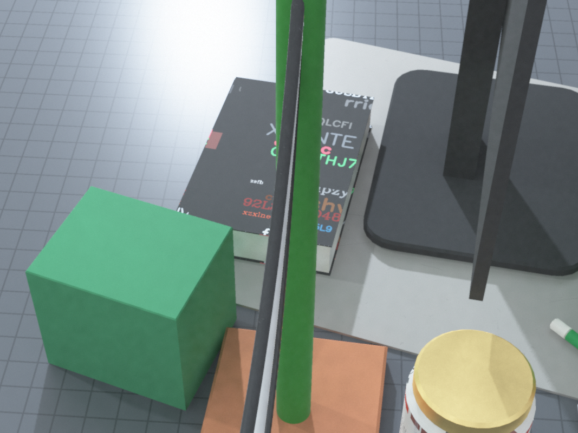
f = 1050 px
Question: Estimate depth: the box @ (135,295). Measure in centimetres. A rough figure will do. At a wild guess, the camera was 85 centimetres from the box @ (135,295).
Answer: 65

